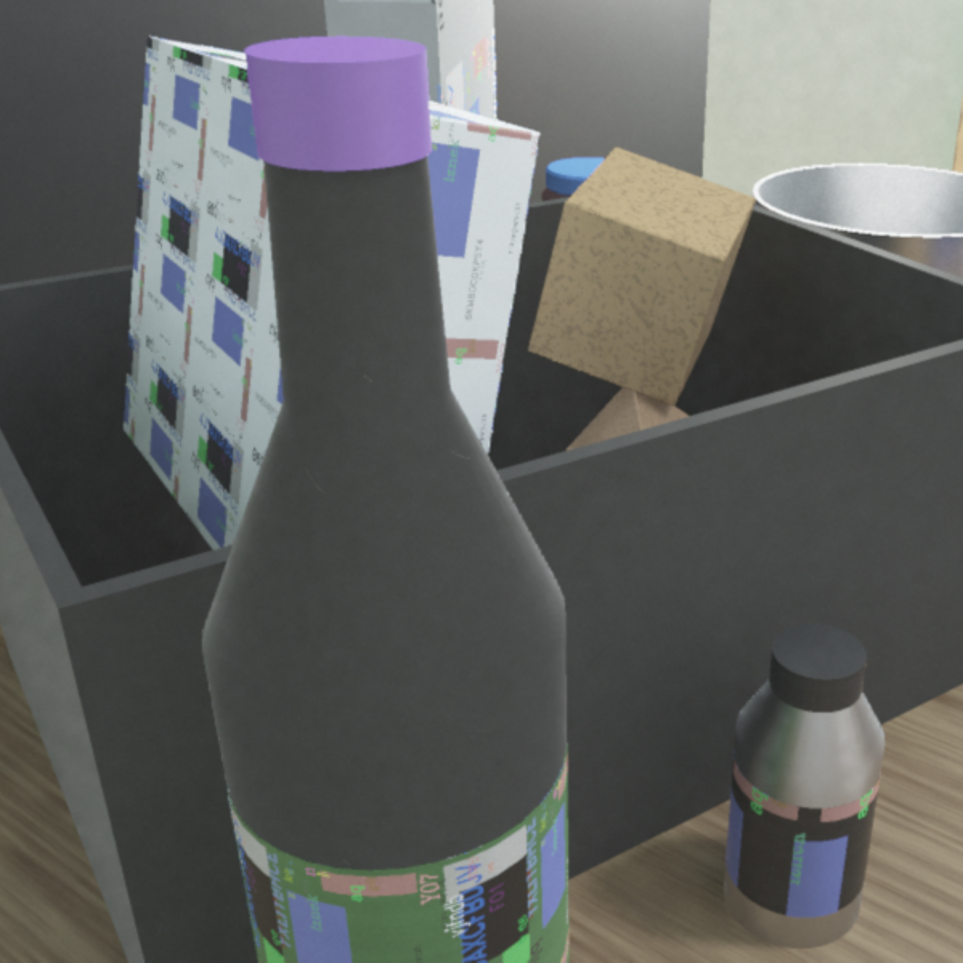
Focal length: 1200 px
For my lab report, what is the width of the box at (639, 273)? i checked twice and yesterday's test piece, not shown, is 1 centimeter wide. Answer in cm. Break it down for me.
Depth ≈ 50.3 cm
Endpoints: (555, 243), (718, 303)
Apparent size = √((718 - 555)² + (303 - 243)²) = 174 px
Actual size = depth × apparent size / focal length = 50.3 × 174 / 1200 = 7.3 cm
